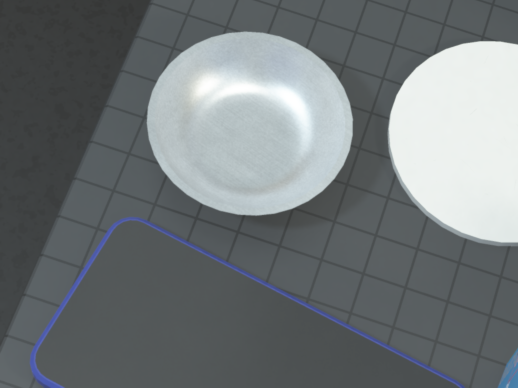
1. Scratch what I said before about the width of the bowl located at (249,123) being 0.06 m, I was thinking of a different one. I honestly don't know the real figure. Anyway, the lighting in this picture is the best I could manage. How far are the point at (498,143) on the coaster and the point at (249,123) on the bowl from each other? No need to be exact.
0.1 m.
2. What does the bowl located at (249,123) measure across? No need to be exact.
0.08 m.
